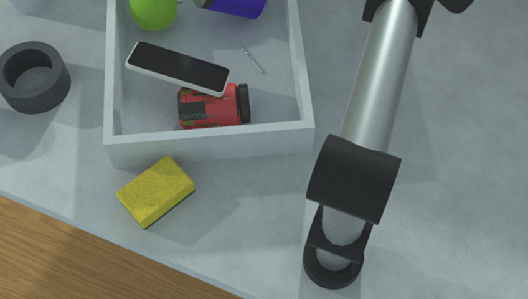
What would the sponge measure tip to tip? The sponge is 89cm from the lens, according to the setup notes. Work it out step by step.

Distance from the camera = 89.0 cm (as stated)
Edges: (129, 212), (182, 170)
Span in pixels = √((182 − 129)² + (212 − 170)²) = 68 px
Focal length ≈ 630 px
Real span = distance from the camera × span in pixels / focal length = 89.0 × 68 / 630 = 9.6 cm
